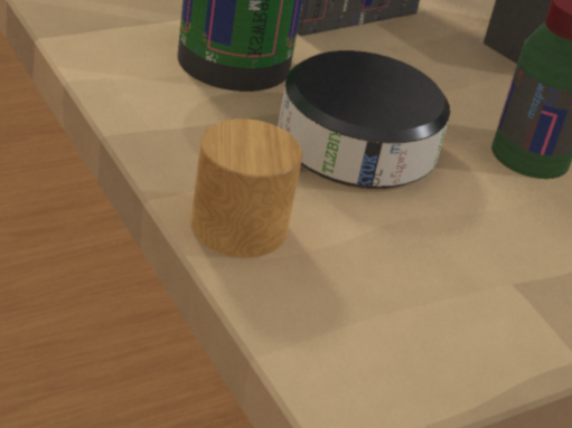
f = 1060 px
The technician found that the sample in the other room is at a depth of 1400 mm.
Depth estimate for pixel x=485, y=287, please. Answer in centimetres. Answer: 47.7cm
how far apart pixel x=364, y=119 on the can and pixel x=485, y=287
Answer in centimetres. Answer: 10cm
